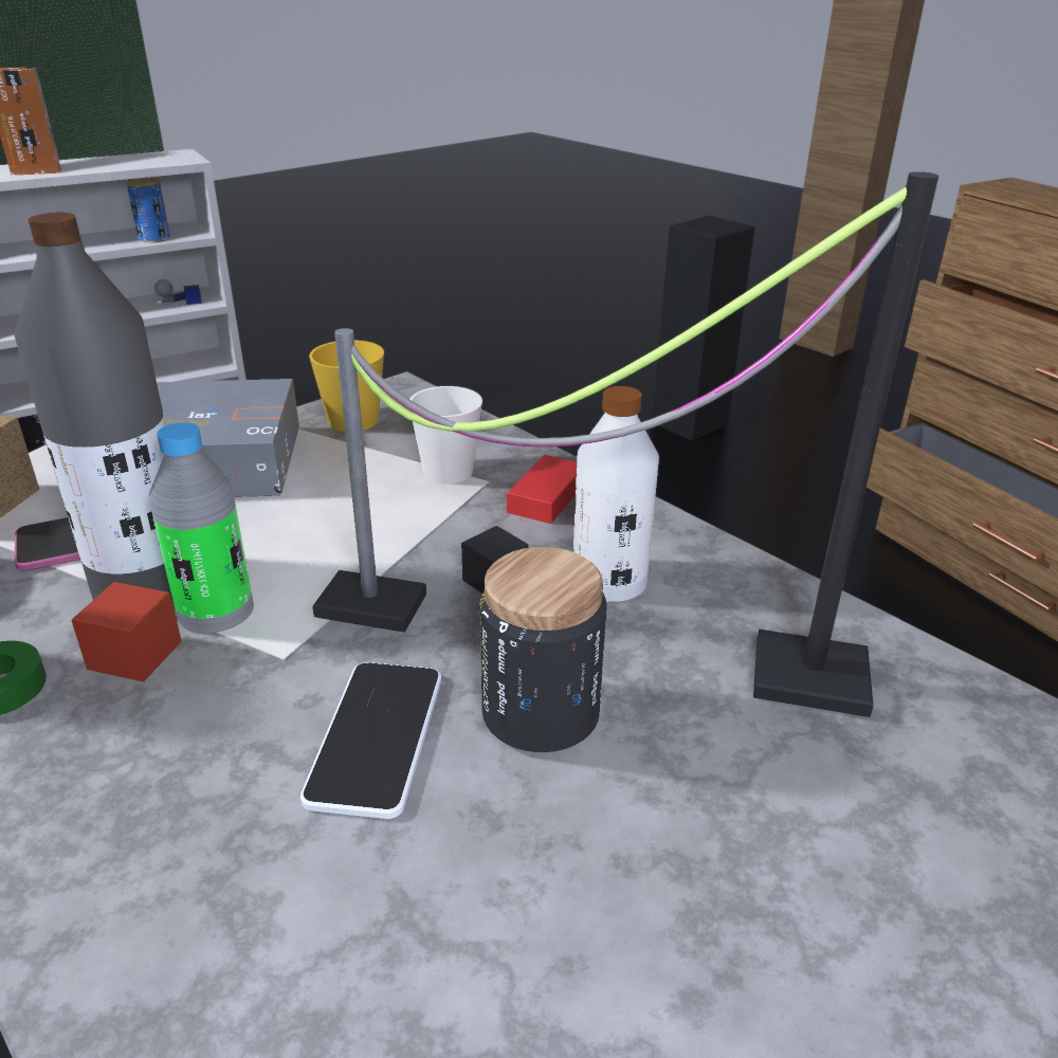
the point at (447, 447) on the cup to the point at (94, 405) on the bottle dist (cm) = 35
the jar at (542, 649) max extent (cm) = 14
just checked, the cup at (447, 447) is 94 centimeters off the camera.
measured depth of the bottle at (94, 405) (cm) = 68
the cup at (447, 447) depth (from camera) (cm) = 94
